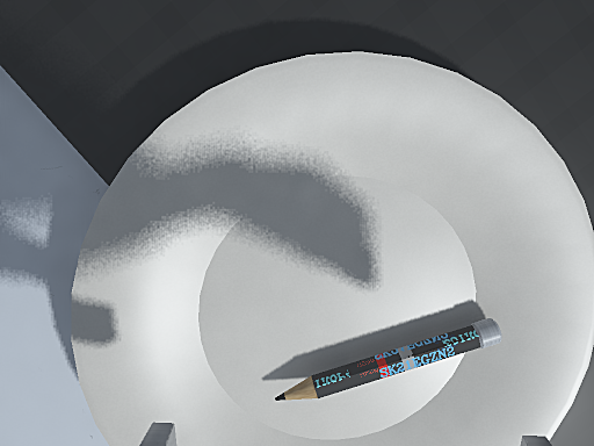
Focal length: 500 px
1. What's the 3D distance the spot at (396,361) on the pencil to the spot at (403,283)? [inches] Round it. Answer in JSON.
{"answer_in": 1}
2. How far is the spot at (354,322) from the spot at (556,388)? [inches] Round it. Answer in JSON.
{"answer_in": 3}
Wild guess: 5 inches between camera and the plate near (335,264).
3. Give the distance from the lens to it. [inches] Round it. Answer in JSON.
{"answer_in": 7}
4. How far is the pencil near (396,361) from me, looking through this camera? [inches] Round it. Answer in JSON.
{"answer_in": 7}
